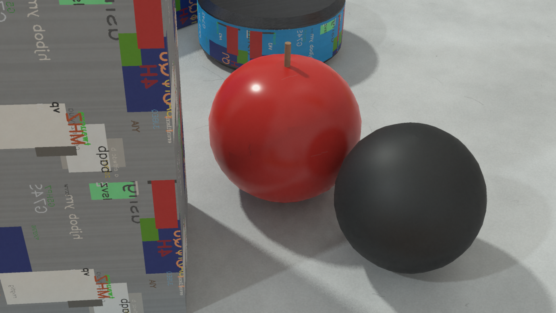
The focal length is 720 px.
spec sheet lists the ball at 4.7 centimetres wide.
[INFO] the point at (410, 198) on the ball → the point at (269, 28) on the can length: 14.2 centimetres.
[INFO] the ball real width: 4.7 centimetres.
